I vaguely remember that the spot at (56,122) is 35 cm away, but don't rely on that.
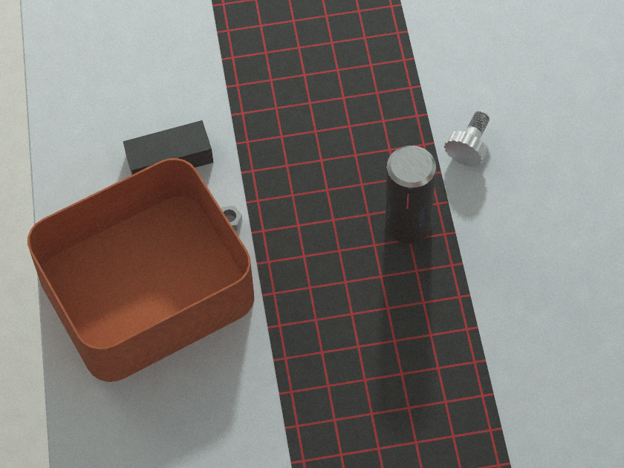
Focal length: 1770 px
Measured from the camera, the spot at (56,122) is 210 cm away.
